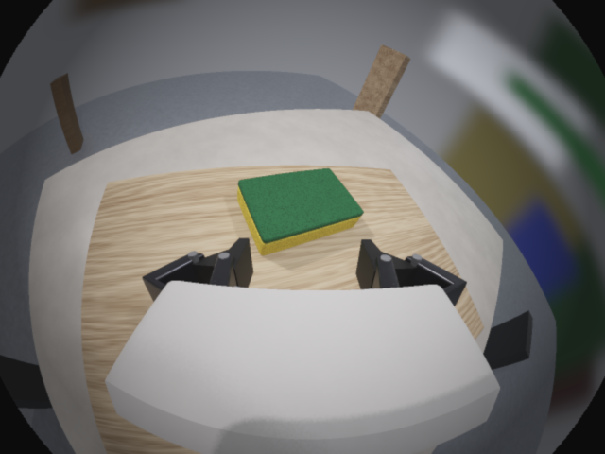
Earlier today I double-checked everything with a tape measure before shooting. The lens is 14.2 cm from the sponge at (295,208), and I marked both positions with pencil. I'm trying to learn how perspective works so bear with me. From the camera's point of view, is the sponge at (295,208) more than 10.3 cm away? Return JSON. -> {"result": true}
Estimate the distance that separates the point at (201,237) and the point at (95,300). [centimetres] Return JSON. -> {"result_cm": 8.9}
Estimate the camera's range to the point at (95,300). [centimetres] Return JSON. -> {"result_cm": 8.1}
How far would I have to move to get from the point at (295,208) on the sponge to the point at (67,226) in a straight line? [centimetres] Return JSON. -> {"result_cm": 19.9}
